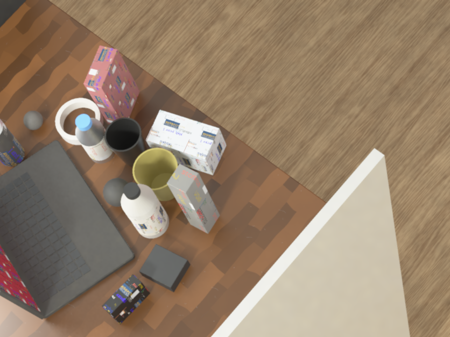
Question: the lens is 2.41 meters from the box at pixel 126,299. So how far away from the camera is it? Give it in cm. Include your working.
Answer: Distance from the camera ≈ 241.0 cm (your figure)
No estimate is needed, so the answer is 241.0 cm.
